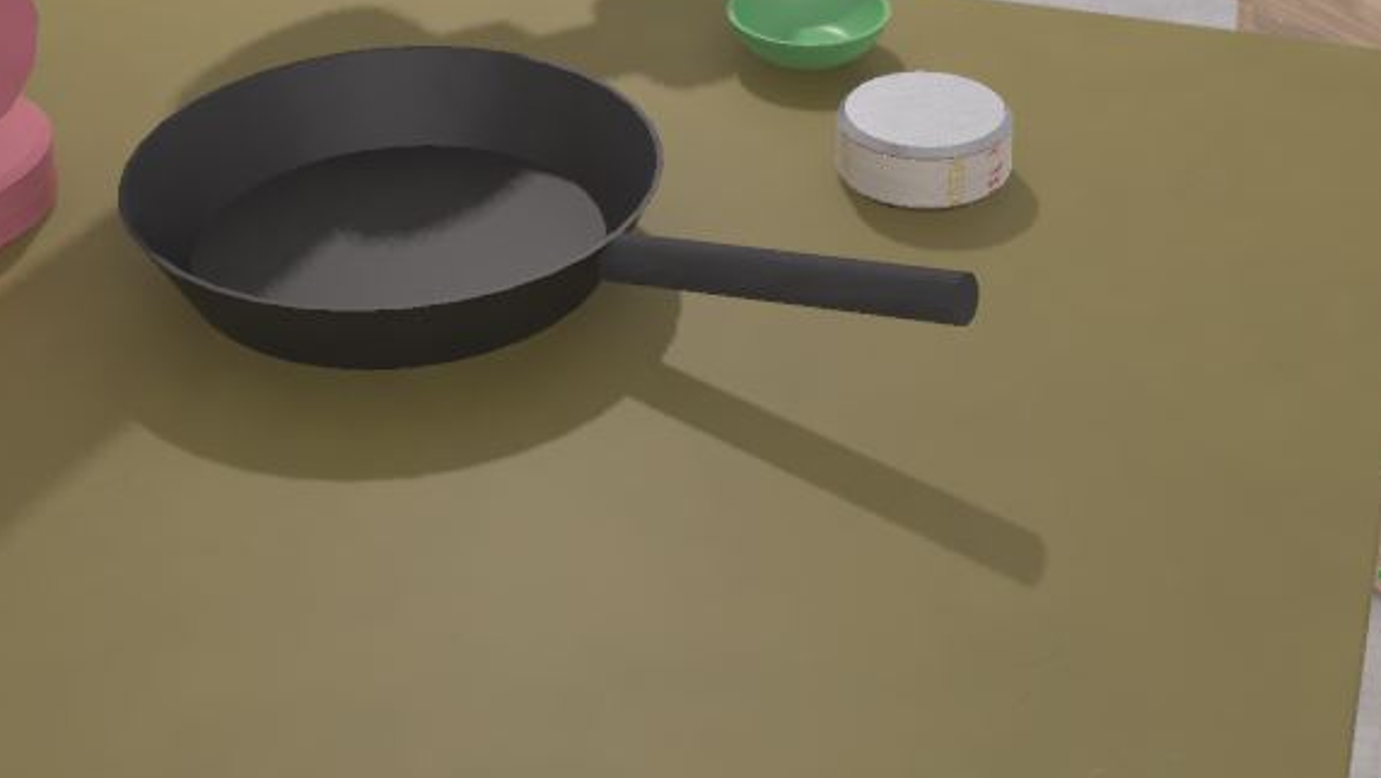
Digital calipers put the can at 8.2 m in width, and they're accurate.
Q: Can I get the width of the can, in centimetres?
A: 8.2 m can't be right. It looks like about 8.2cm.
